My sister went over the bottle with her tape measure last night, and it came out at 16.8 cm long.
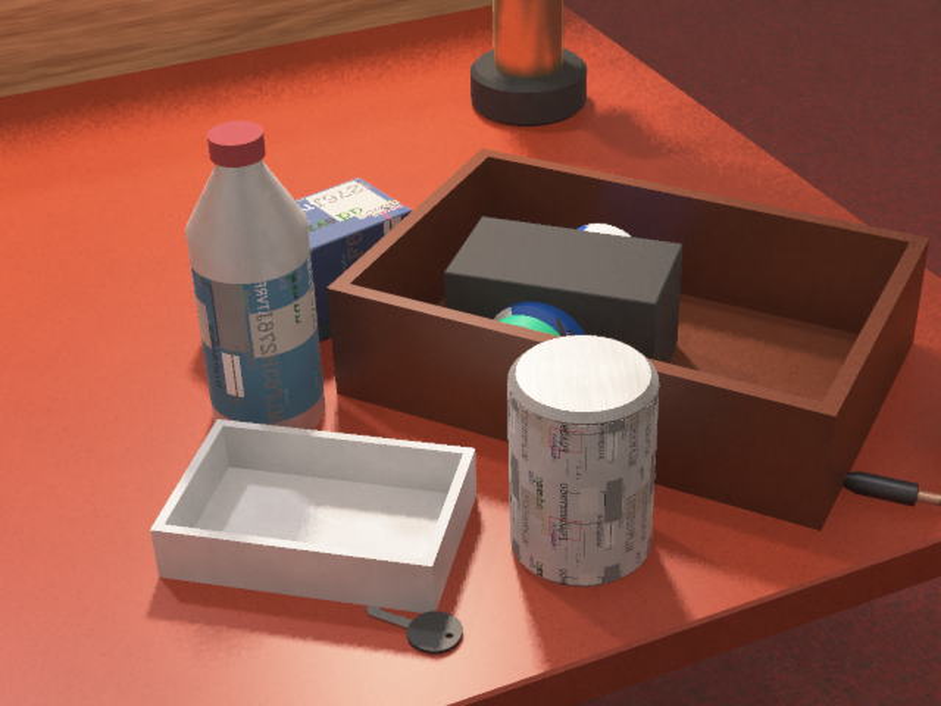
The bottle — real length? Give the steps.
True size = 16.8 cm, as given
Answer: 16.8 cm
